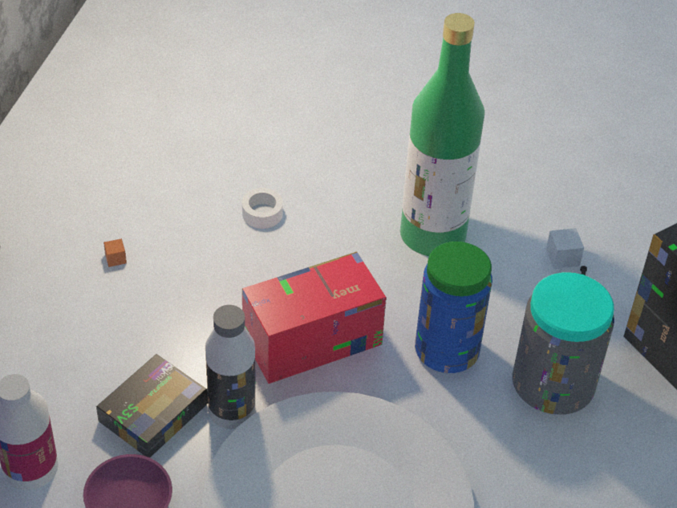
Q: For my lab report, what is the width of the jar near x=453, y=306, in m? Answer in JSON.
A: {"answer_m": 0.07}
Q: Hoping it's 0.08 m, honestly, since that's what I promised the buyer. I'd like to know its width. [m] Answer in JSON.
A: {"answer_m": 0.07}
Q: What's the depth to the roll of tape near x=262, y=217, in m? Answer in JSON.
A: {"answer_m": 1.56}
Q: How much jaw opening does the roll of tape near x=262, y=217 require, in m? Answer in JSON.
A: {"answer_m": 0.05}
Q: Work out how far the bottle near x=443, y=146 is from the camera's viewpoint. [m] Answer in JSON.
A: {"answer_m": 1.43}
